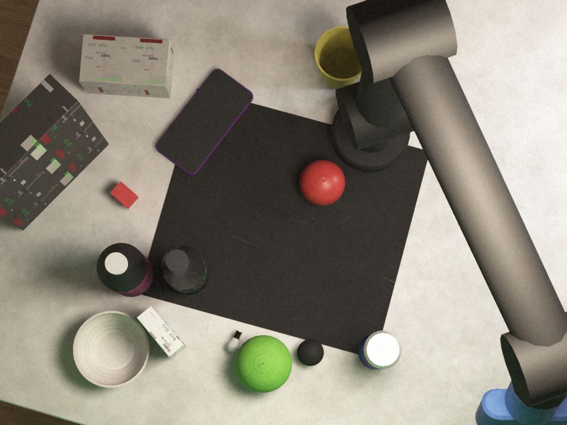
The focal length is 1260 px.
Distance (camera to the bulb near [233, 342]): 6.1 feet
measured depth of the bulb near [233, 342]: 6.1 feet
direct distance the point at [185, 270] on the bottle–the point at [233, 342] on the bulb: 0.7 feet
